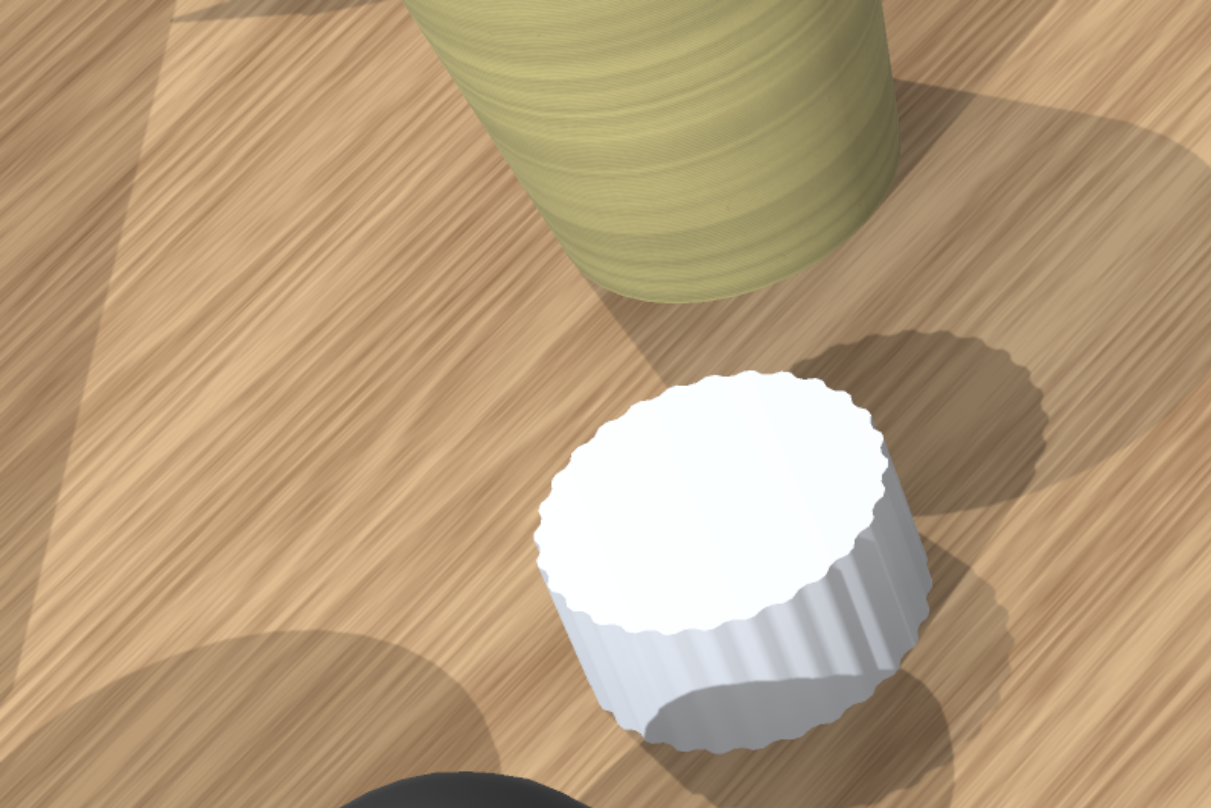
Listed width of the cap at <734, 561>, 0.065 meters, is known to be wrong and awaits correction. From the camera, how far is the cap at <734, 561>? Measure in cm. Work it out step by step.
Physical size ≈ 4.8 cm
Edge pixels: (568, 635), (901, 489)
Apparent size = √((901 − 568)² + (635 − 489)²) = 364 px
Focal length ≈ 5470 px
Depth = focal length × physical size / apparent size = 5470 × 4.8 / 364 = 72.1 cm
